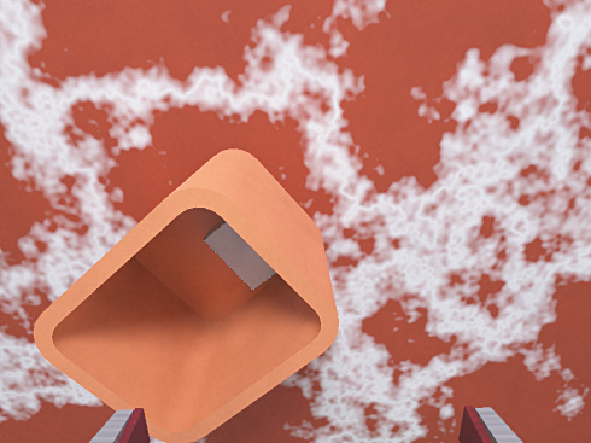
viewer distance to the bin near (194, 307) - 245 mm
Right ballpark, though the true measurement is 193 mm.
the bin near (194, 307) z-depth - 193 mm
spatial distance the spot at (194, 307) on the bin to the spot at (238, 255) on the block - 47 mm
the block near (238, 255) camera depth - 168 mm
